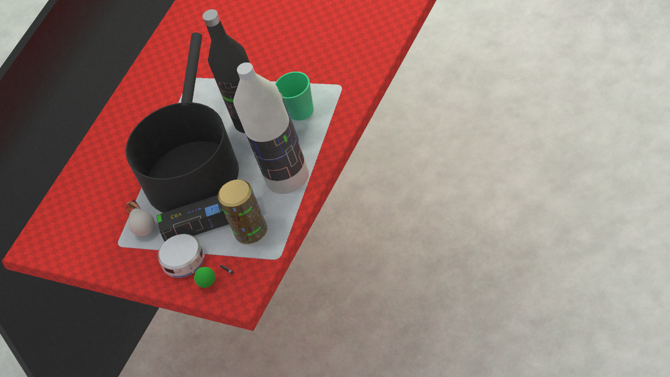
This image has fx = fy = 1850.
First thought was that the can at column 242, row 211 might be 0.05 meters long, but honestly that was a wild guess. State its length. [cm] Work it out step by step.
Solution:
Distance: about 349.5 cm
Edge pixels: (230, 181), (255, 241)
Apparent span = sqrt((255 - 230)^2 + (241 - 181)^2) = 65 px
Actual span = distance * apparent span / focal length = 349.5 * 65 / 1850 = 12.3 cm
